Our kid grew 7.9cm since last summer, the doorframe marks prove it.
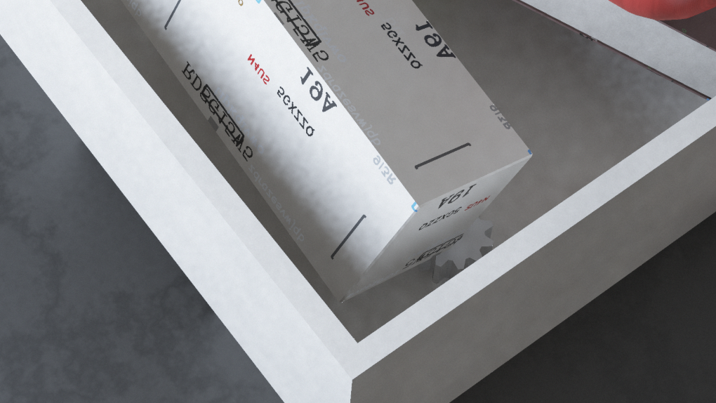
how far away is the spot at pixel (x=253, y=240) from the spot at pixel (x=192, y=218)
5.7cm
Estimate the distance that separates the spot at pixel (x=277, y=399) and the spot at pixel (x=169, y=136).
14.4cm
